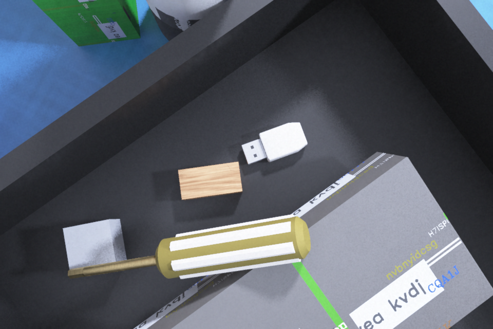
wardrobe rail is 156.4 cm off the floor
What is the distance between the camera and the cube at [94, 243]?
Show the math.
Physical size ~ 2.3 cm
Edges: (91, 222), (98, 263)
Size in the image = sqrt((98 - 91)**2 + (263 - 222)**2) = 42 px
Focal length ~ 530 px
Depth = focal length * physical size / size in the image = 530 * 2.3 / 42 = 29.0 cm
